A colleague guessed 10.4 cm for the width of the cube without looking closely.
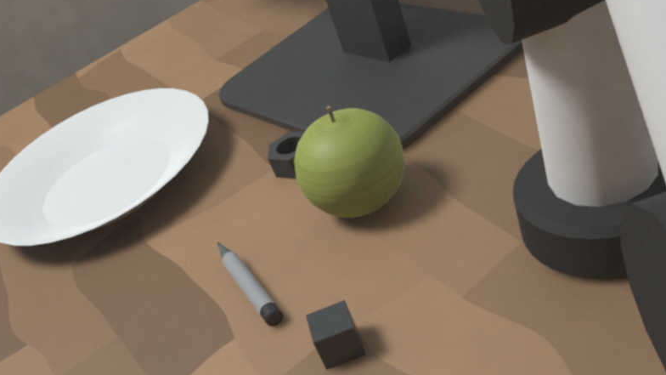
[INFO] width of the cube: 2.3 cm
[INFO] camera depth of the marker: 47.4 cm
